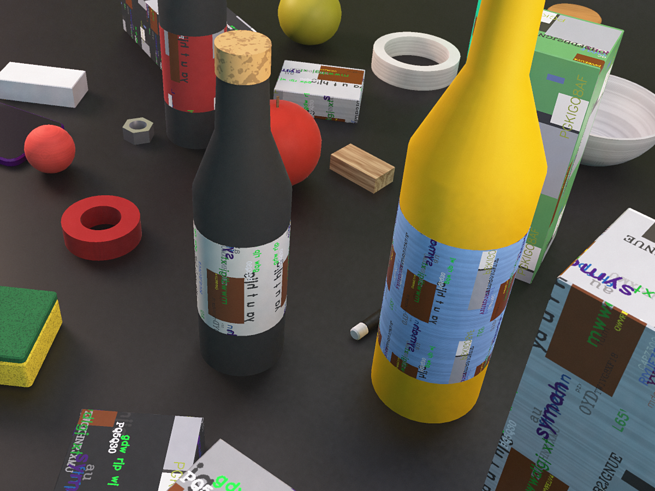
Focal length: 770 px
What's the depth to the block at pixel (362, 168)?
710 millimeters

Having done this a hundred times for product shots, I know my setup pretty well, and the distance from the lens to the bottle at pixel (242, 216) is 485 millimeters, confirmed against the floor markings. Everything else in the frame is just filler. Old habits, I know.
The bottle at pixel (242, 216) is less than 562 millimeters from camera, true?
yes

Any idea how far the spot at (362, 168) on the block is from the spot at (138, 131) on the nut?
237 millimeters

